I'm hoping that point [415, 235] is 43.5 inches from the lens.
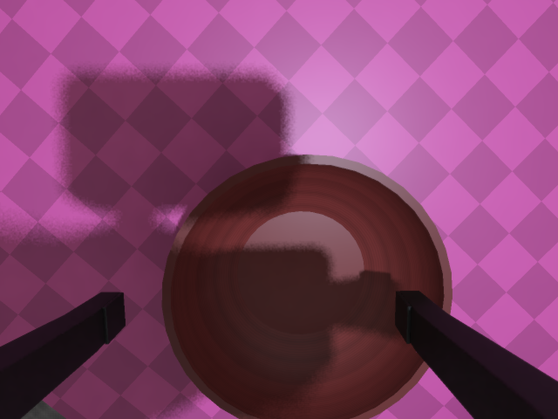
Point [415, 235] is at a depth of 5.8 inches.
